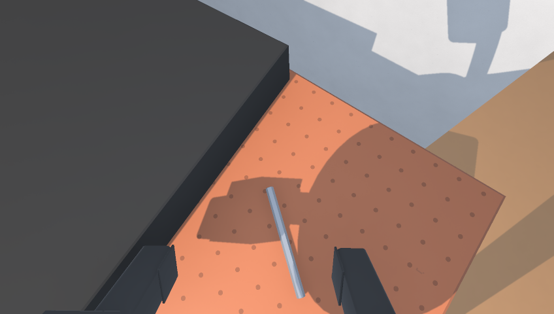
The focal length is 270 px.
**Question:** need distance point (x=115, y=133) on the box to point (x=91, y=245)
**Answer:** 5.3 cm.

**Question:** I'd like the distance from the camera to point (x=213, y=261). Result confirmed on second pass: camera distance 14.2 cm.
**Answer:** 14.2 cm.

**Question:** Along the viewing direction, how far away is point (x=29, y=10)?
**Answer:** 16.4 cm.

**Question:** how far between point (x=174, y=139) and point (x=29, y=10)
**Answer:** 13.4 cm.

